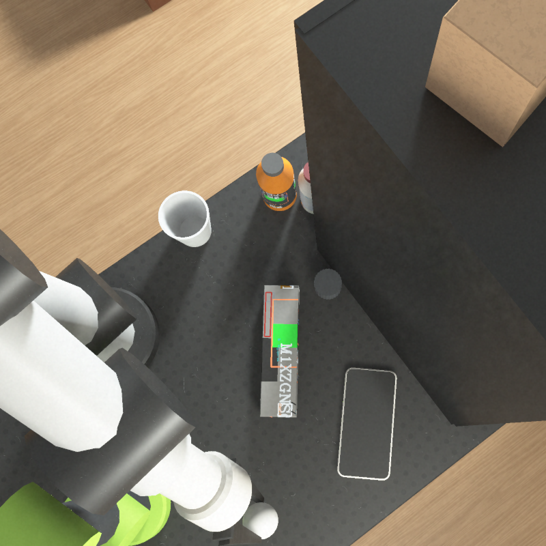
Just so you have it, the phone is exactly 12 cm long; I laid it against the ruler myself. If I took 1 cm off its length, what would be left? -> 11 cm
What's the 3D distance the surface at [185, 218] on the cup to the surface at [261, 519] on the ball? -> 37.1 cm
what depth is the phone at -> 85.9 cm
